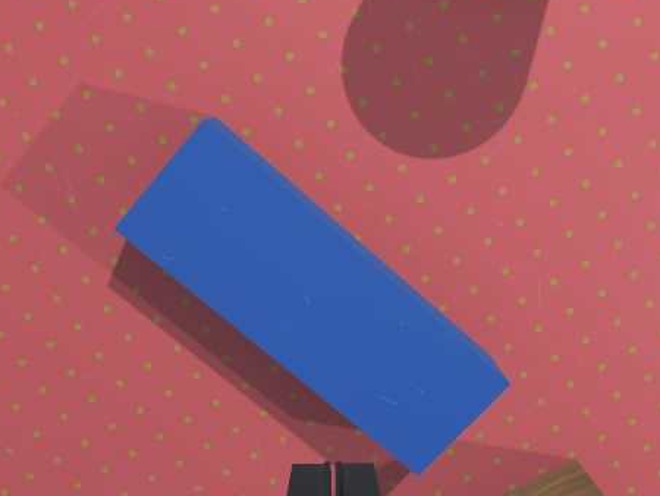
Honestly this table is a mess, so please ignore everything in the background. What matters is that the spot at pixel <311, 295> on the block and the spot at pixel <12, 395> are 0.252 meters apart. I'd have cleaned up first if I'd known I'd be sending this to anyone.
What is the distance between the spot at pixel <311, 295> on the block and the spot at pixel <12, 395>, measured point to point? The stated value is 0.252 meters.
